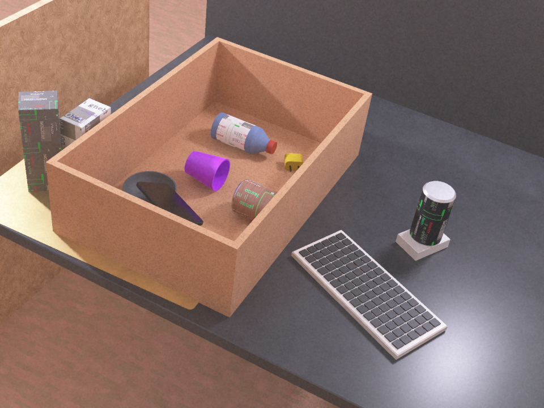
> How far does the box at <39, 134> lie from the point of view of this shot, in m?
1.48
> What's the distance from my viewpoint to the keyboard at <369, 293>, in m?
1.43
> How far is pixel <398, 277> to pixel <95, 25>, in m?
1.09
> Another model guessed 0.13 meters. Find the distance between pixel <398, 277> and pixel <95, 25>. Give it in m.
1.09
